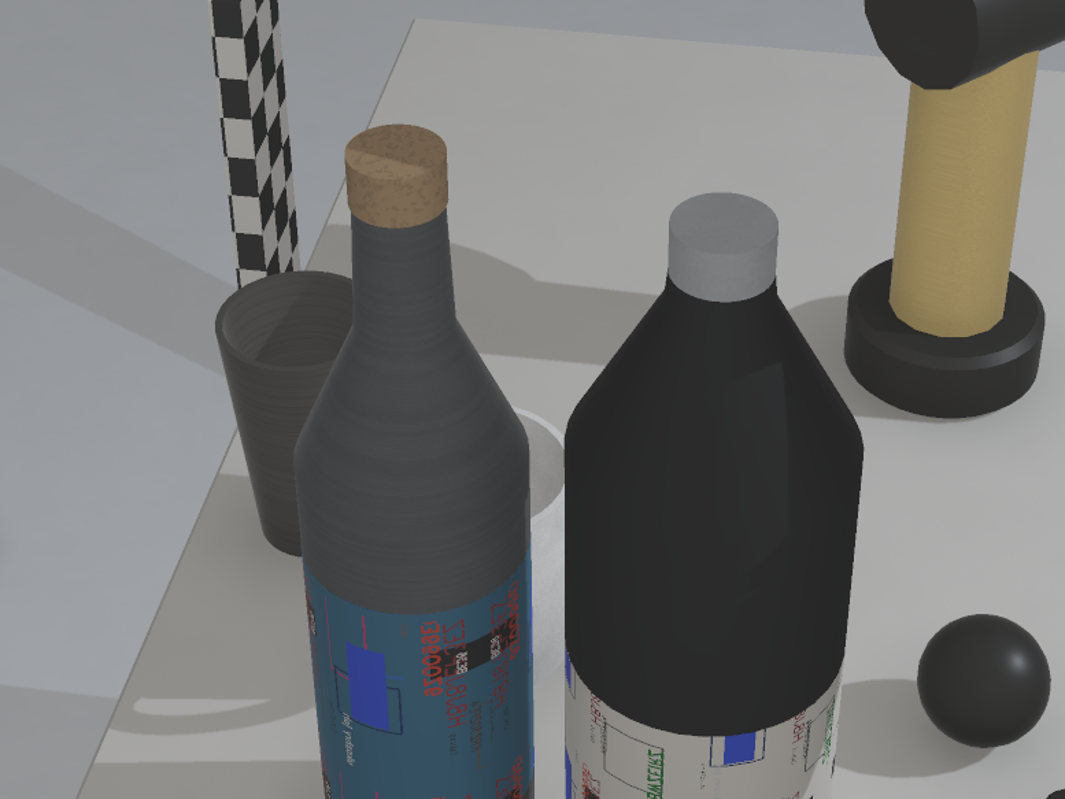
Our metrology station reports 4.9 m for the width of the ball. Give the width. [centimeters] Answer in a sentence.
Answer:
4.9 m can't be right. It looks like about 4.9 cm.
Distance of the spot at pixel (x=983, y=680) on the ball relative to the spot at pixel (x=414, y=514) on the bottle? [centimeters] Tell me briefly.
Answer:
Straight line: 26 cm.
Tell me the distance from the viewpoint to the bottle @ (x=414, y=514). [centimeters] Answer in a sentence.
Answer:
It's about 72.8 cm away.
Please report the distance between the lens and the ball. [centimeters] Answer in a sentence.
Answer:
Its depth is about 87.6 cm.
